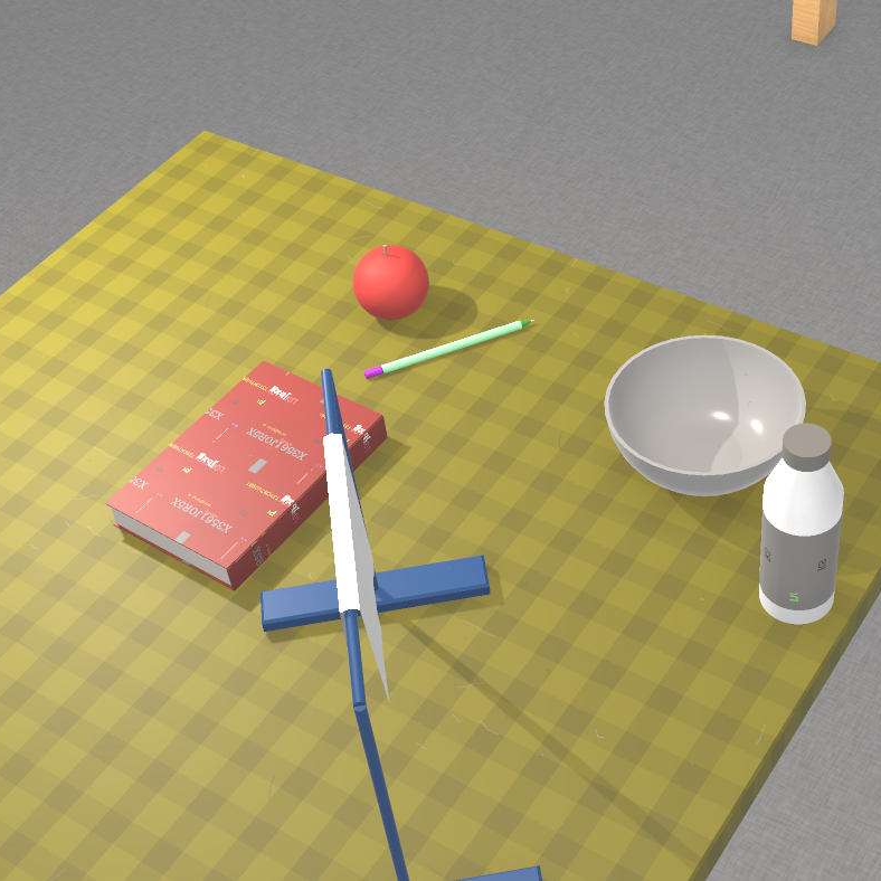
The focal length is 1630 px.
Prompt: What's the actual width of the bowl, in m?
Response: I'd put it at 0.145 m.

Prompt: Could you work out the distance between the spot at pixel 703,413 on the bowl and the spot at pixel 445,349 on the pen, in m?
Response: About 0.221 m, straight-line.

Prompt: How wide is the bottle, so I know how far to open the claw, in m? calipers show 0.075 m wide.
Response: 0.075 m

